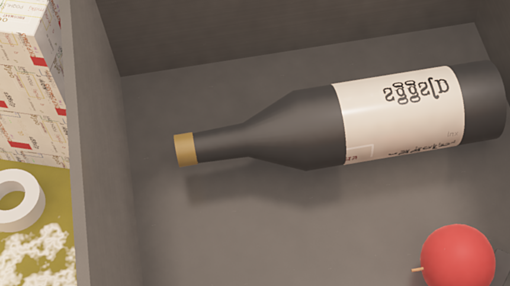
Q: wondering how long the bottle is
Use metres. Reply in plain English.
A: The span of the bottle along its longest direction is 0.302 m.
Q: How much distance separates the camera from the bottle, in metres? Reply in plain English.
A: The depth of the bottle is 0.64 m.
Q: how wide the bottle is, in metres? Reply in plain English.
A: For the bottle, the width is 0.074 m.
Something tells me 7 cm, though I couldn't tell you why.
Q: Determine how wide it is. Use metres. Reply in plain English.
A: For the bottle, the width is 0.074 m.
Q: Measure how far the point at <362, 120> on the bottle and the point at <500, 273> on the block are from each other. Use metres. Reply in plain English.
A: Taking depth into account, the point at <362, 120> on the bottle and the point at <500, 273> on the block are 0.181 m apart.
